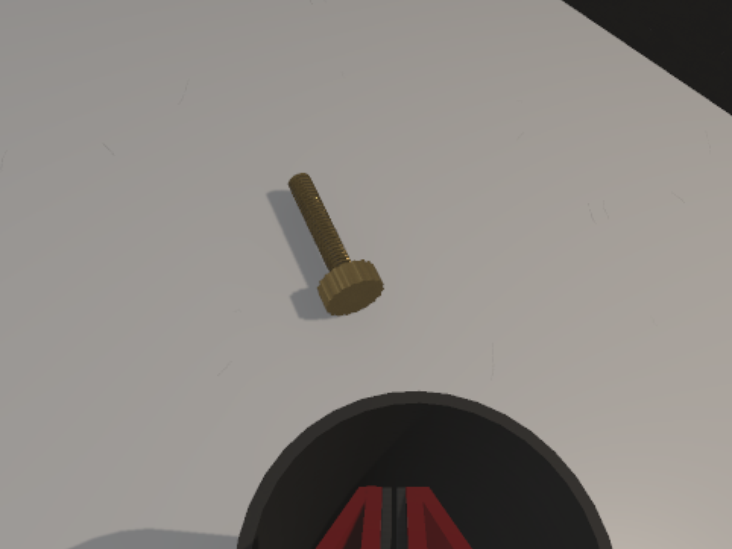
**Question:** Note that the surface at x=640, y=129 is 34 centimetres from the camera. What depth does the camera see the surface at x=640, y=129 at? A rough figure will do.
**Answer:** Based on your figure, 34 centimetres.

